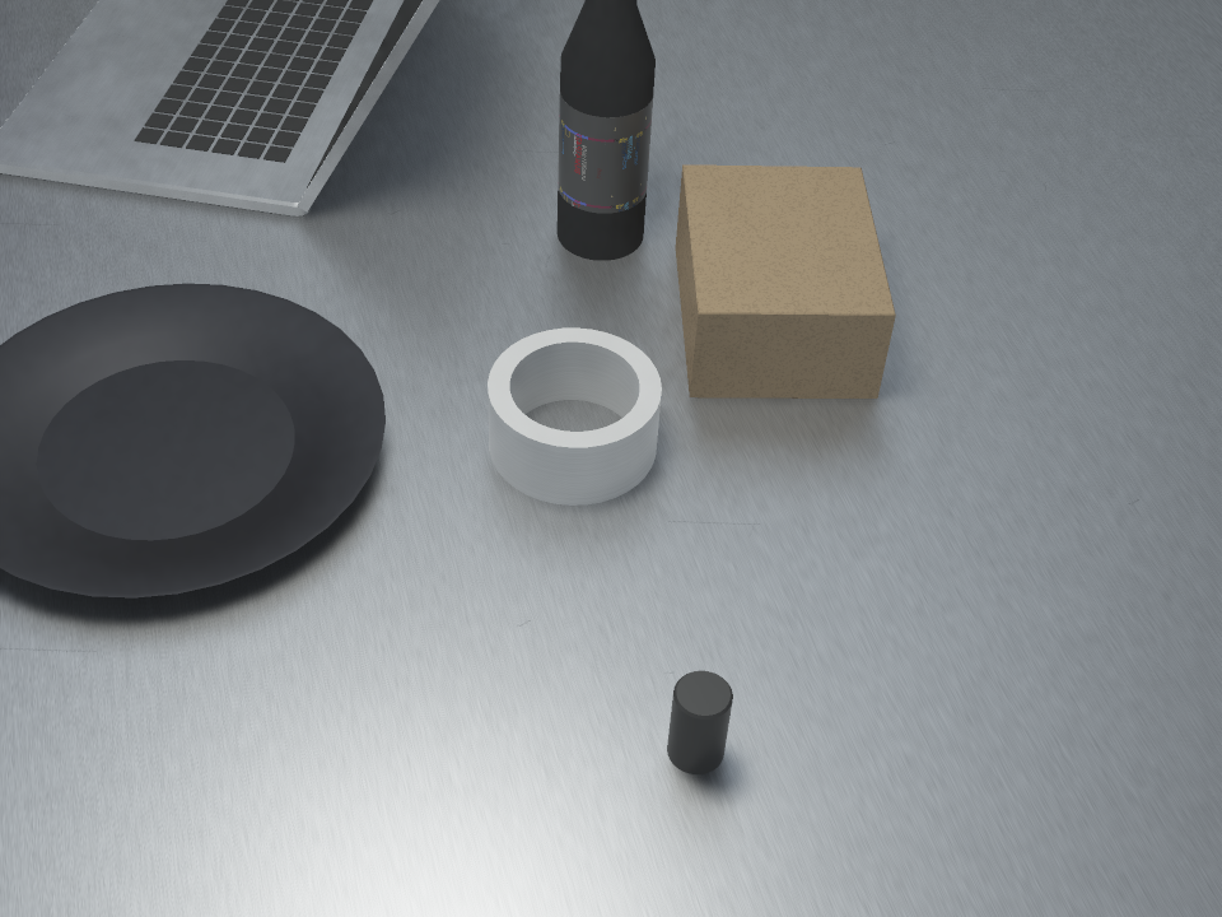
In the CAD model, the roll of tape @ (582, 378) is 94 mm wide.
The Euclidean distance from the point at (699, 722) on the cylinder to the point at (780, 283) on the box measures 302 mm.
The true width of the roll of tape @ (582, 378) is 94 mm.
